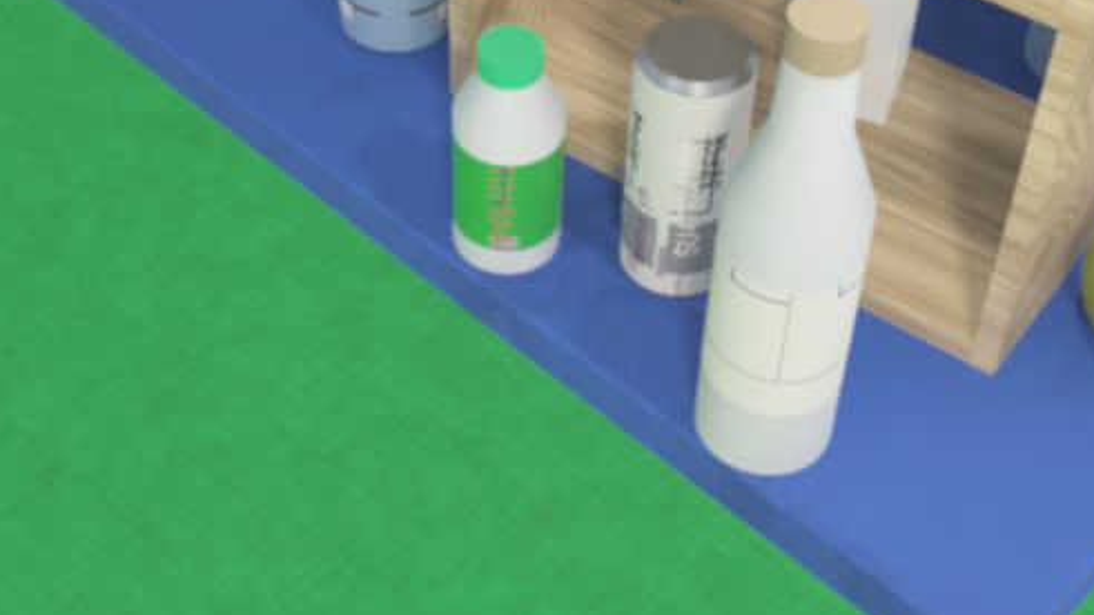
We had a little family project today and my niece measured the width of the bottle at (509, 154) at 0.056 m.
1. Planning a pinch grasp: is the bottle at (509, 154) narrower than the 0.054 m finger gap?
No.
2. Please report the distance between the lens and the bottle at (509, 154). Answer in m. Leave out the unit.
0.978
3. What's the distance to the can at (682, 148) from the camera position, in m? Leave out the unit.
0.948
